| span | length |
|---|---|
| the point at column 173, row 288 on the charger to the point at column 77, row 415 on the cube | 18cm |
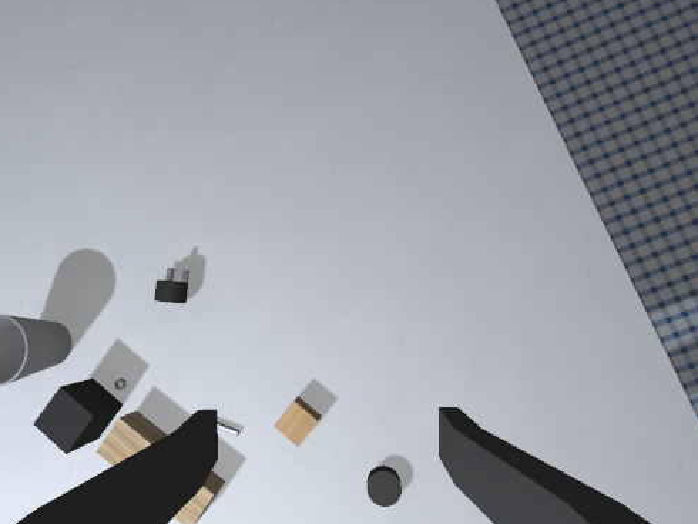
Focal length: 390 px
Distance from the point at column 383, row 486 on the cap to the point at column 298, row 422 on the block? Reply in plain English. The direct distance between the point at column 298, row 422 on the block and the point at column 383, row 486 on the cap works out to 12.1cm.
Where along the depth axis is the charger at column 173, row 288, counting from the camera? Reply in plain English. The scene depth at the charger at column 173, row 288 is 46.5cm.
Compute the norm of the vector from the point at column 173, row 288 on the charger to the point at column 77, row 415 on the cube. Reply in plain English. A string stretched from the point at column 173, row 288 on the charger to the point at column 77, row 415 on the cube would measure 18cm.
